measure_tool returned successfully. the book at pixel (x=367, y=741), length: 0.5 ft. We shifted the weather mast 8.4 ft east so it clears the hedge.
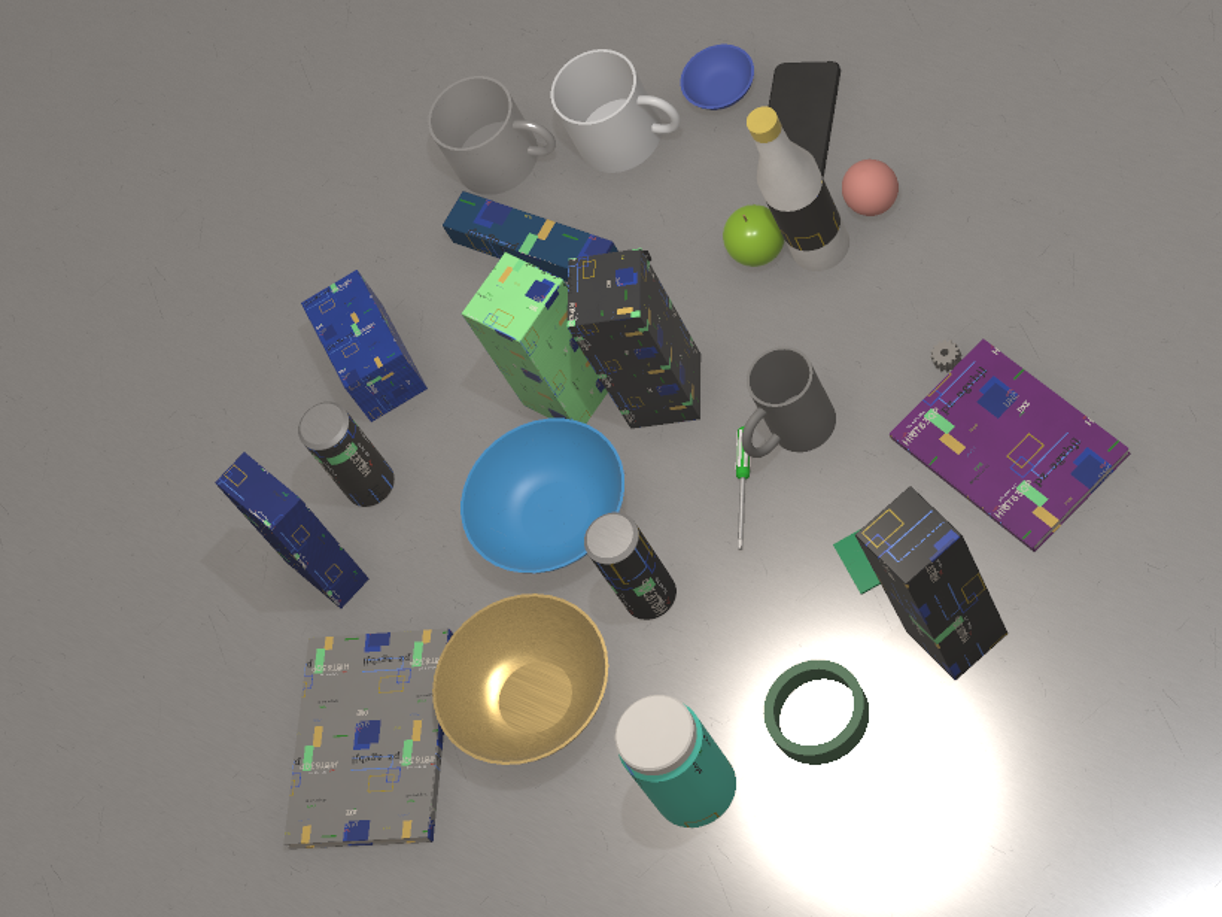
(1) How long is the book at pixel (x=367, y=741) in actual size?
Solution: 0.5 ft
